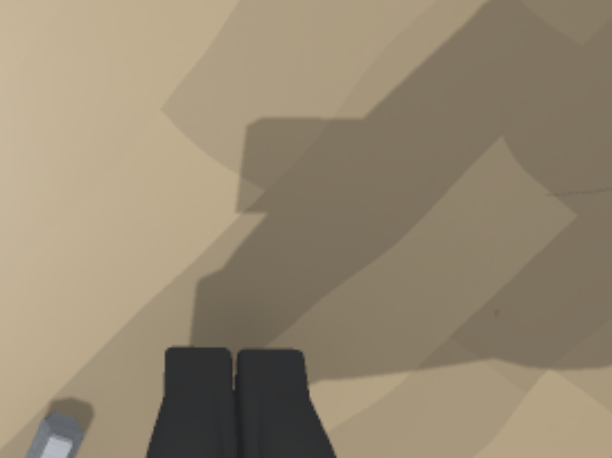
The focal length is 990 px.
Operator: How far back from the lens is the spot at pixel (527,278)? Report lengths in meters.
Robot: 0.156
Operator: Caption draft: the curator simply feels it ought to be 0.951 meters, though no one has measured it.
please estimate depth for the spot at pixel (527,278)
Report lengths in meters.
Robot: 0.156
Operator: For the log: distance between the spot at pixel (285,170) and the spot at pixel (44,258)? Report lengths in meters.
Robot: 0.038
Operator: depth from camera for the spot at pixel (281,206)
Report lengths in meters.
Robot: 0.146
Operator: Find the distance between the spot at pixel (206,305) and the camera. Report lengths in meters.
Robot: 0.152
